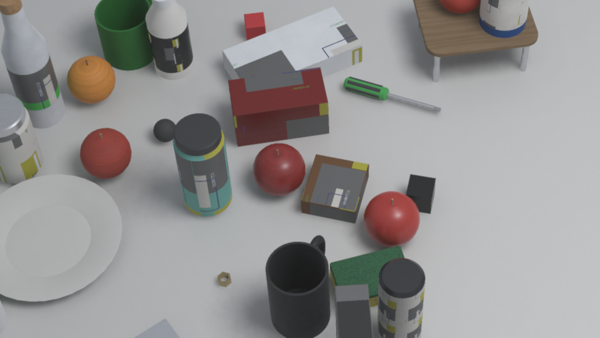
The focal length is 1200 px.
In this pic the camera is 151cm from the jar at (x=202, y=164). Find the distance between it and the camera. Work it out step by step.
Depth = 151.0 cm (given)
So the depth is 151.0 cm.
